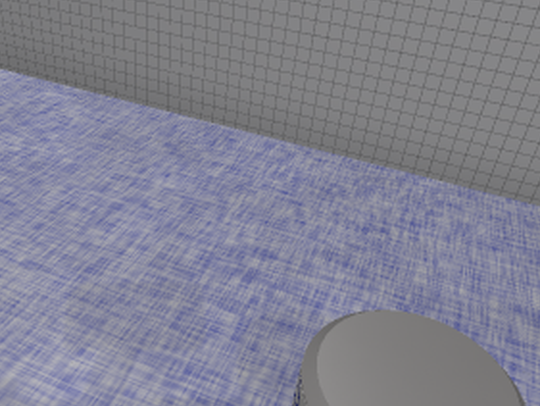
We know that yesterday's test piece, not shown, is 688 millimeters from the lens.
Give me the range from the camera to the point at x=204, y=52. 559 millimeters
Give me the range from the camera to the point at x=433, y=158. 540 millimeters
